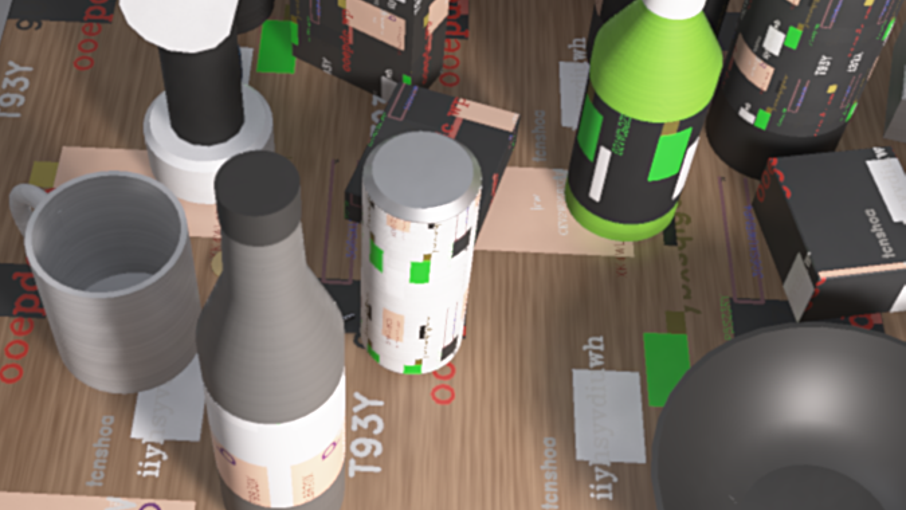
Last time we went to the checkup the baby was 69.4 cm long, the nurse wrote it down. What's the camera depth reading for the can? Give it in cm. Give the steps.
Actual span ≈ 5.1 cm
Edges: (361, 251), (471, 254)
Span in the image = √((471 - 361)² + (254 - 251)²) = 110 px
Focal length ≈ 1330 px
Depth = focal length · actual span / span in the image = 1330 · 5.1 / 110 = 61.7 cm
